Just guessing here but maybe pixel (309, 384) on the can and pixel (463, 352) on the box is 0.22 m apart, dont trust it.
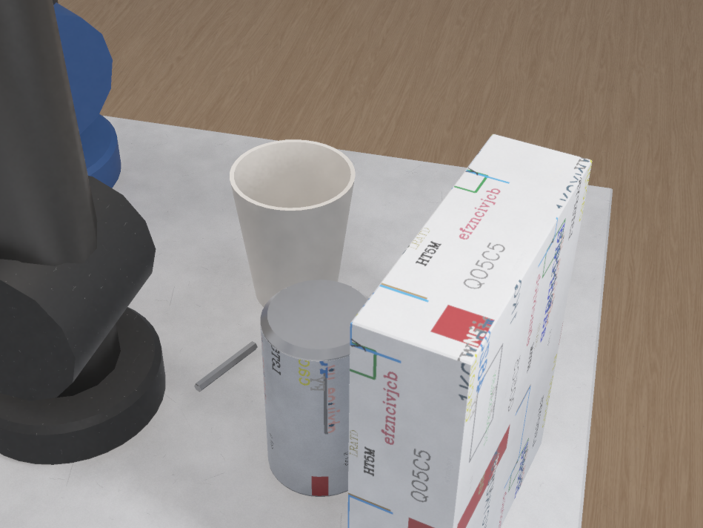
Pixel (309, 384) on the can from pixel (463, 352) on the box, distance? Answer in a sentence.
The straight-line distance between pixel (309, 384) on the can and pixel (463, 352) on the box is 0.167 m.
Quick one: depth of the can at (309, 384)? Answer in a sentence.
The can at (309, 384) is at a depth of 0.584 m.
